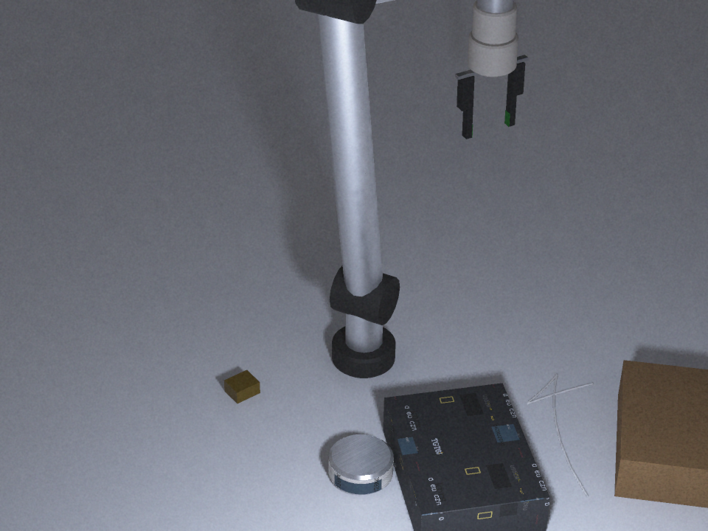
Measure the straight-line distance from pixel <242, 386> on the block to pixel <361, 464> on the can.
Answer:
0.23 m
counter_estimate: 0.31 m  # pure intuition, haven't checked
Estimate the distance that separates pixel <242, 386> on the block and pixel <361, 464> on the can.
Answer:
0.23 m
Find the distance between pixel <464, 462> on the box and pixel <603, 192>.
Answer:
0.76 m
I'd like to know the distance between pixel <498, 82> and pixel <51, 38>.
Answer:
0.86 m
